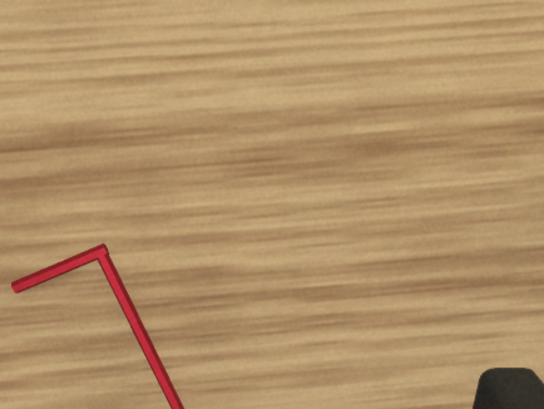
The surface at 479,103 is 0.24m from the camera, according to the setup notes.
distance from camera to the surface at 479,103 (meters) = 0.24
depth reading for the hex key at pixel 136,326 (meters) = 0.235
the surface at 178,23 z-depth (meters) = 0.219
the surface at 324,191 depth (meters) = 0.239
